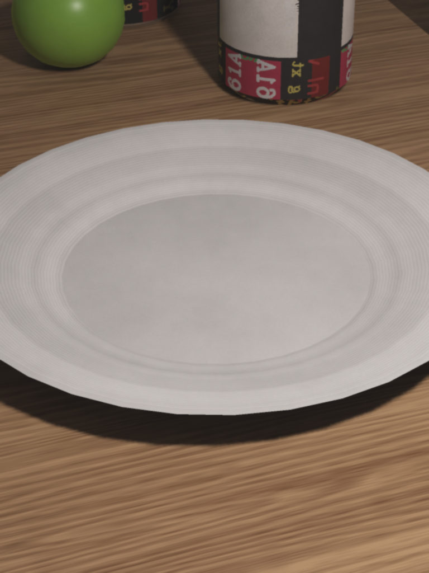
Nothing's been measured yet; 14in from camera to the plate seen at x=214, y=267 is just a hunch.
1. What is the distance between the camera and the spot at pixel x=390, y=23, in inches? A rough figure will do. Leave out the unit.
32
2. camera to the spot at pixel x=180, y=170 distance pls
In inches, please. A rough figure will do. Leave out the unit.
25
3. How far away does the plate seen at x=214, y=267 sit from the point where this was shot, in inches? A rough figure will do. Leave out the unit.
23
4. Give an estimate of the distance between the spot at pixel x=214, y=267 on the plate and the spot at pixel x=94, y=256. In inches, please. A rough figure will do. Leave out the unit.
2
